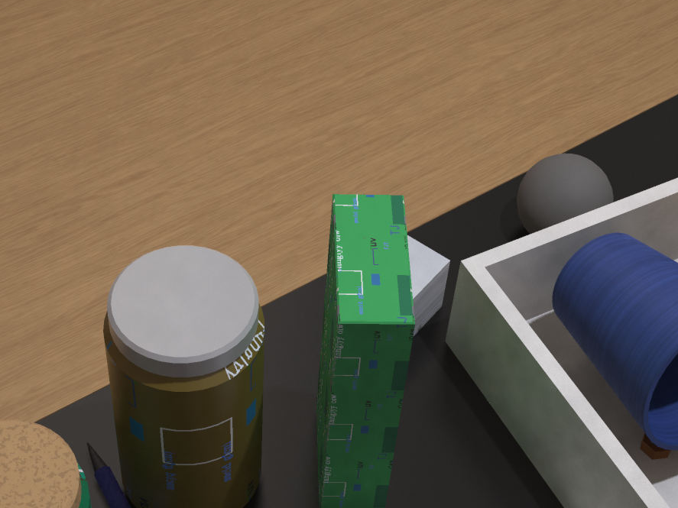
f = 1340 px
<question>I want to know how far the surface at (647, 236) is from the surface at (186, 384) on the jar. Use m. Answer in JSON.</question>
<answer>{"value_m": 0.337}</answer>
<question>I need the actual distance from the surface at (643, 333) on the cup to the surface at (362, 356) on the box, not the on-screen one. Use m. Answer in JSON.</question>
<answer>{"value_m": 0.17}</answer>
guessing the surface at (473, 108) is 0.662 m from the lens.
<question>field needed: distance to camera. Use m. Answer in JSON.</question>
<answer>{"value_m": 2.022}</answer>
